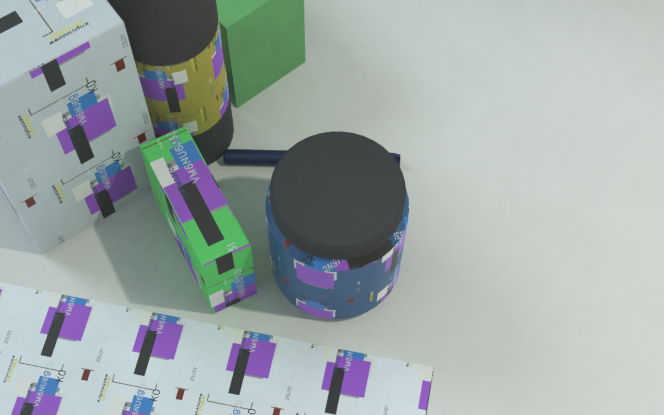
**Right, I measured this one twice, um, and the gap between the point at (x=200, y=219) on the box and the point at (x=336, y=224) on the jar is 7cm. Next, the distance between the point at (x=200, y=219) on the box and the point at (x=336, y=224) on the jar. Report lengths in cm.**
7

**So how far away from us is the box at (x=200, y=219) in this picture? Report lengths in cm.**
48.8

